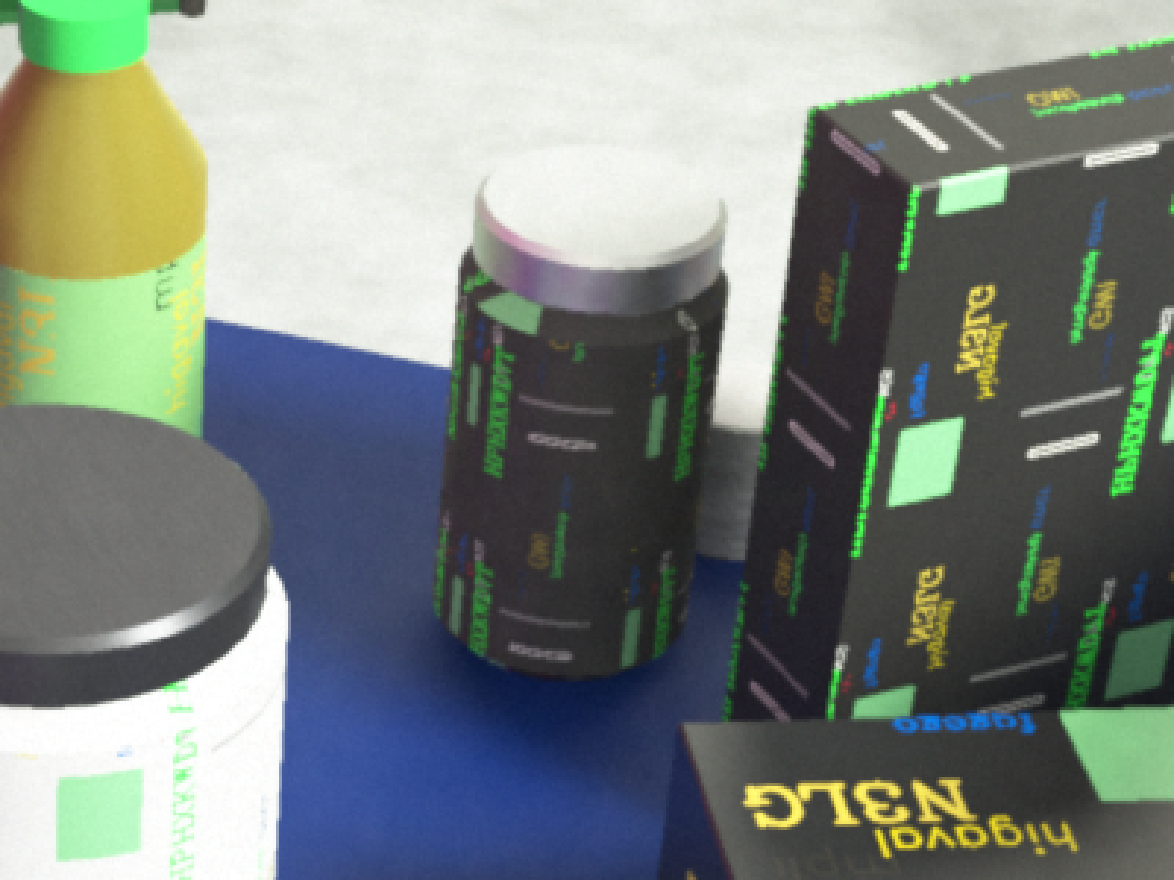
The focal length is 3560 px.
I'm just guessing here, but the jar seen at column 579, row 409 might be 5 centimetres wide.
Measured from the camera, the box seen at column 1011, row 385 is 72.4 centimetres away.
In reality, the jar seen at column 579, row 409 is 5.9 centimetres wide.
